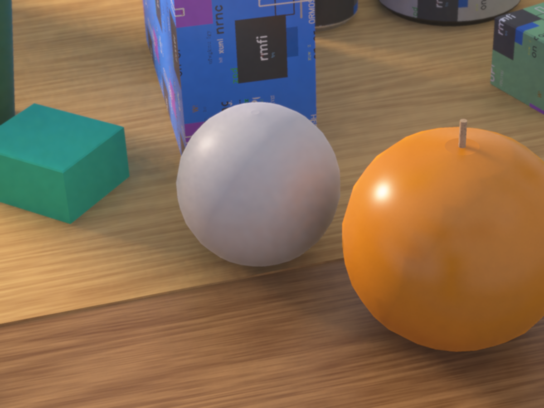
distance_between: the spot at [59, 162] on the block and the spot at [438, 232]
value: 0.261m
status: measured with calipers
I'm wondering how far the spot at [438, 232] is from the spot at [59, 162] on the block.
0.261m
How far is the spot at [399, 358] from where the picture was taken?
0.622m
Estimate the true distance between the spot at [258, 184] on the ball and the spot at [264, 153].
0.017m
